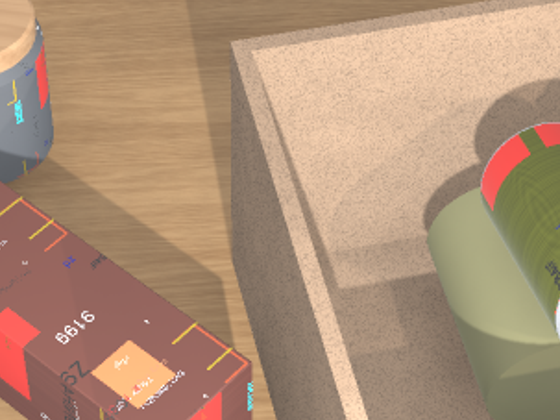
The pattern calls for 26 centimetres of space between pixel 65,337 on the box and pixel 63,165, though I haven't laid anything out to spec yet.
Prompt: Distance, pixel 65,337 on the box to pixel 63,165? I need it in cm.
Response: 19.1 centimetres

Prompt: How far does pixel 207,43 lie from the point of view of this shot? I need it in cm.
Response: 117.5 centimetres

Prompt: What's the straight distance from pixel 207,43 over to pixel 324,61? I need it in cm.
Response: 23.8 centimetres

